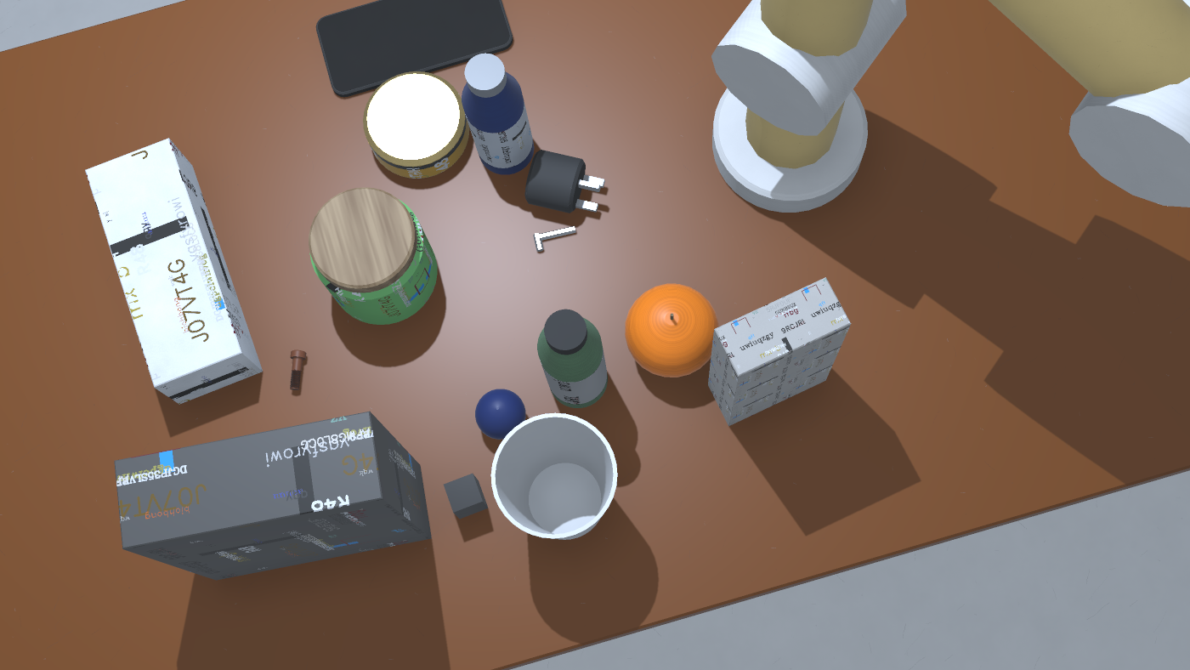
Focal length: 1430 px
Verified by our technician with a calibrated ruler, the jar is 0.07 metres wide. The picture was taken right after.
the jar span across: 0.07 metres
